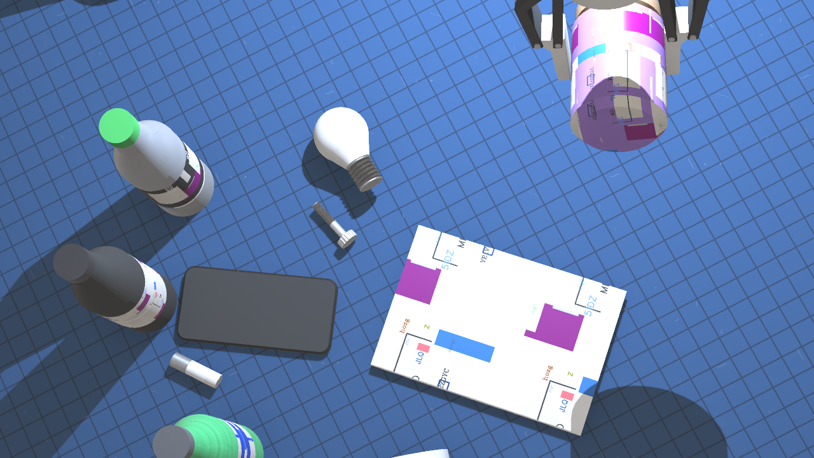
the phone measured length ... 6 inches.
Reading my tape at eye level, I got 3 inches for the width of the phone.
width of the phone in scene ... 3 inches.
